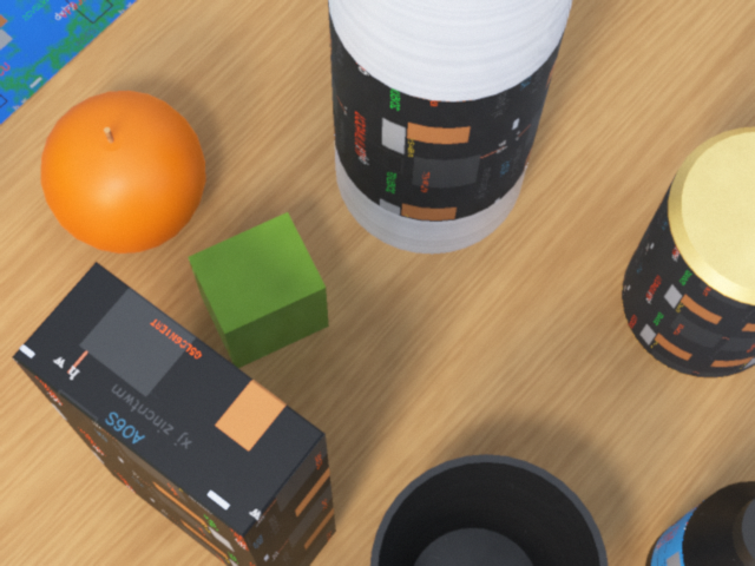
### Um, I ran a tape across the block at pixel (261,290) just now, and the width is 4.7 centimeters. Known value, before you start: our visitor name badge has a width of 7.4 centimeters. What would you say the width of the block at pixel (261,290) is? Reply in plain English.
The physical width of the block at pixel (261,290) comes out to 4.7 centimeters.

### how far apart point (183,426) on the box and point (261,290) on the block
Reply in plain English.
In the real scene, point (183,426) on the box and point (261,290) on the block are separated by 15.9 centimeters, point to point.

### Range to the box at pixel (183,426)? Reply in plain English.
The box at pixel (183,426) is at a depth of 41.8 centimeters.

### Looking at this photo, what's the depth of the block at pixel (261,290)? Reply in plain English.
Relative to the camera, the block at pixel (261,290) sits at a depth of 57.2 centimeters.

